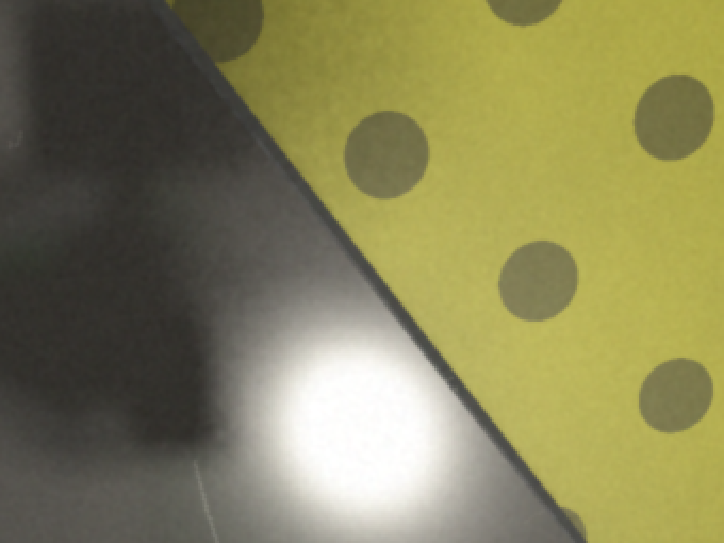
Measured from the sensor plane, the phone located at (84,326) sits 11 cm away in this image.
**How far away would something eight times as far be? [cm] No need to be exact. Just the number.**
88

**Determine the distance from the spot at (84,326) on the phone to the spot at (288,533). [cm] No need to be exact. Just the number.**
4

